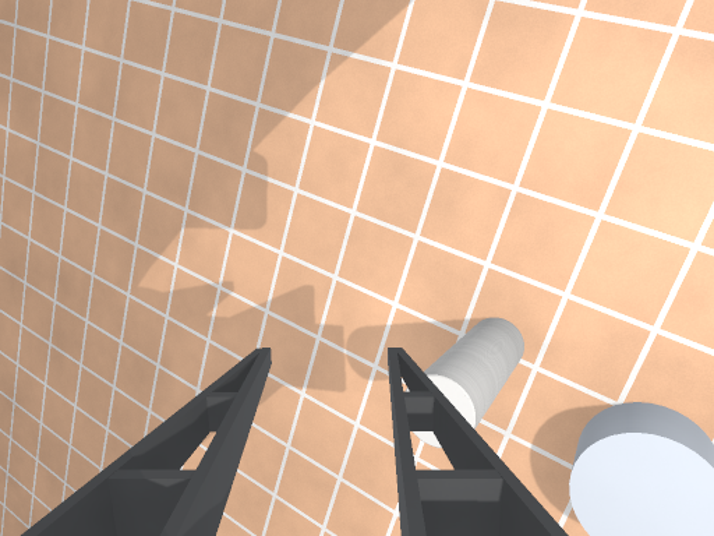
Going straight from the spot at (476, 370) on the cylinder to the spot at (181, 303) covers 22.1 cm.
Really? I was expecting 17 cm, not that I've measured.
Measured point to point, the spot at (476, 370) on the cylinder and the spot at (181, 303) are 22.1 cm apart.
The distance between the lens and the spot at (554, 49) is 22.6 cm.
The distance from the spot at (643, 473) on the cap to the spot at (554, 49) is 17.3 cm.
